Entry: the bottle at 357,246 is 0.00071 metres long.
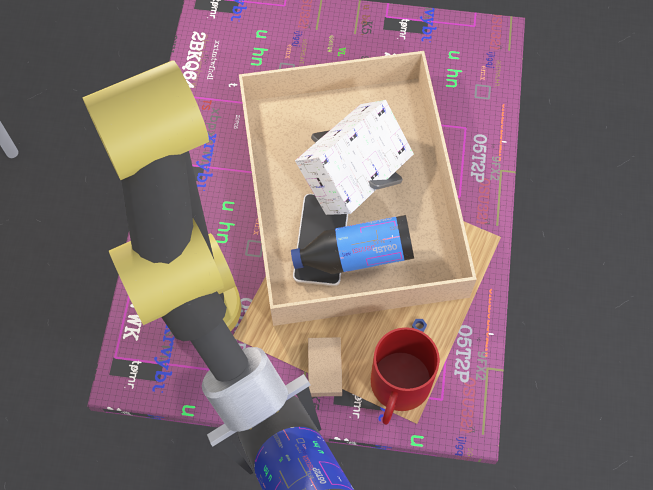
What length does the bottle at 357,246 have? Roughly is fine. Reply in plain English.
0.00071 metres can't be right. It looks like about 0.2 metres.
